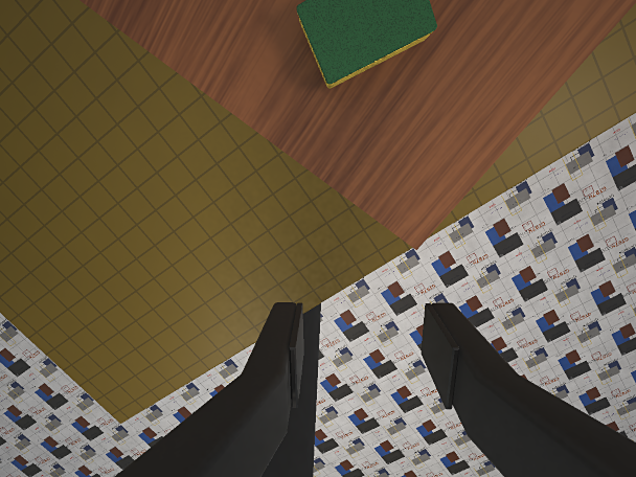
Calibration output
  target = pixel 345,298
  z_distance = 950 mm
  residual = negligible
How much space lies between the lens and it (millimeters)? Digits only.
950

